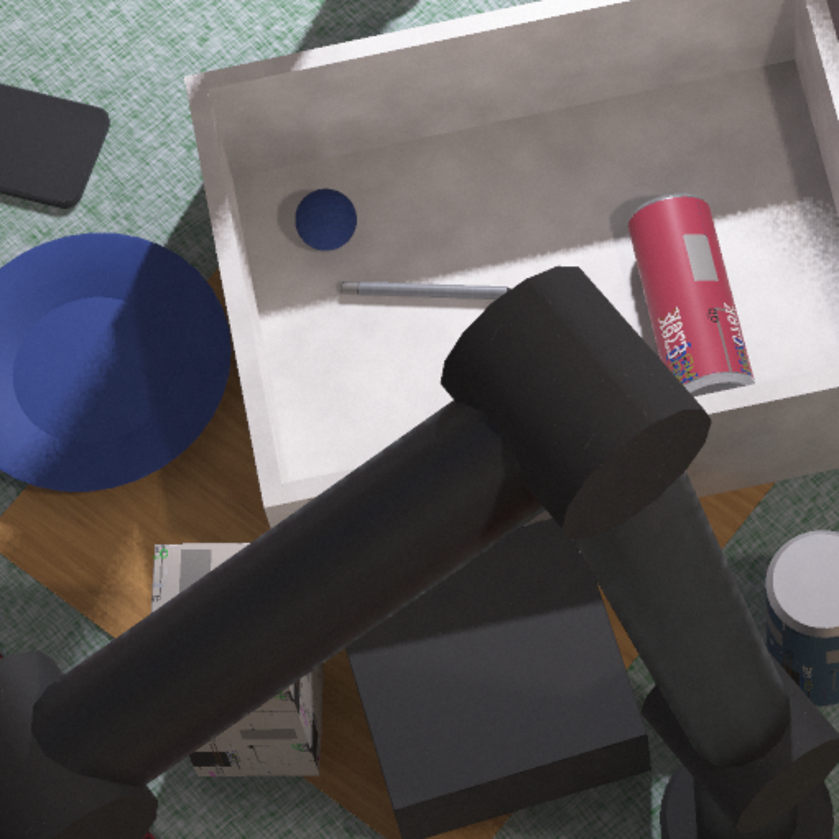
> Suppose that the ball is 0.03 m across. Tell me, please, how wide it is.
0.03 m
